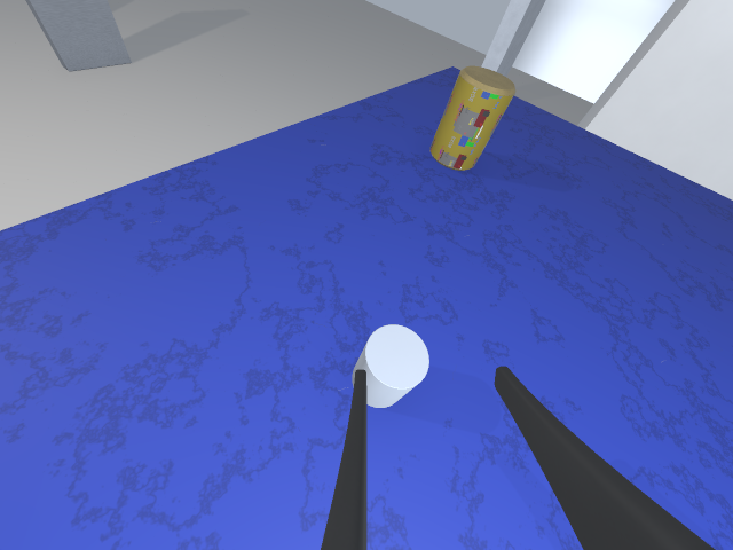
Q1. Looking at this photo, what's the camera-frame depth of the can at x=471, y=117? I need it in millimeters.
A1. Approx. 359 mm

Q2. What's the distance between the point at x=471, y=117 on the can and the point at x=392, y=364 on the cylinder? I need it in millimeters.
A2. Approx. 337 mm

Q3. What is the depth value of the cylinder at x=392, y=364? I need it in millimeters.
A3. Approx. 171 mm

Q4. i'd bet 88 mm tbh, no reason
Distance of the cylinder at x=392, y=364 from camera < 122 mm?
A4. No

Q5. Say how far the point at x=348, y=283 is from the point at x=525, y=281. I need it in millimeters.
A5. Approx. 197 mm

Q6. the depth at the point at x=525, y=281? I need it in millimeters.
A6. Approx. 311 mm

